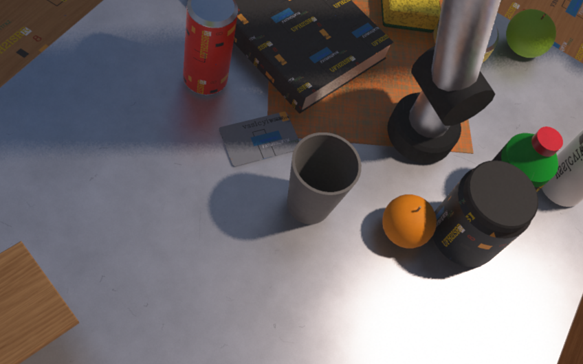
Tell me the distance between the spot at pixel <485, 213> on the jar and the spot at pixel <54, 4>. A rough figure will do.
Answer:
49 inches.
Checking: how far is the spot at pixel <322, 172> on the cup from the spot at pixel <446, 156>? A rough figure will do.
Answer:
7 inches.
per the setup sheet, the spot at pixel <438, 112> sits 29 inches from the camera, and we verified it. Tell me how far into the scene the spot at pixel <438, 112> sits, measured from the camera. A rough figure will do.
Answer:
29 inches.
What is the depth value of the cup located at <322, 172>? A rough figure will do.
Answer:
30 inches.
